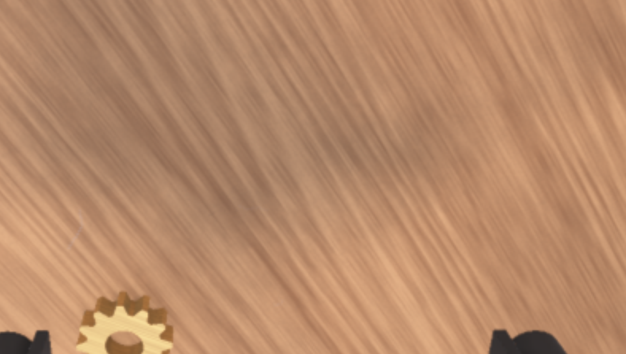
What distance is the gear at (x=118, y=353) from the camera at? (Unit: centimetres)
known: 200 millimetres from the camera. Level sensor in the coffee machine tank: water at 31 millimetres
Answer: It's 20 cm away.
